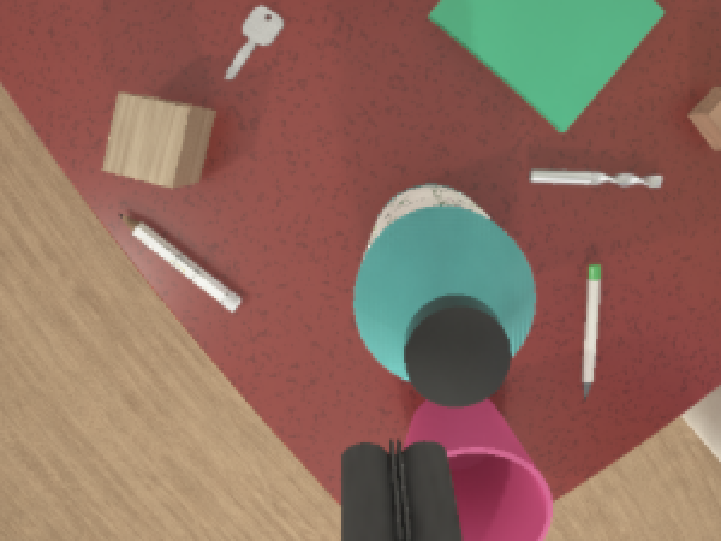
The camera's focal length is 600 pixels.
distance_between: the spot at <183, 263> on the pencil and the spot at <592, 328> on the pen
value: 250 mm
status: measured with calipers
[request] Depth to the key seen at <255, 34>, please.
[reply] 321 mm
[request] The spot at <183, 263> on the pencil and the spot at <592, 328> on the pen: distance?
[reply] 250 mm
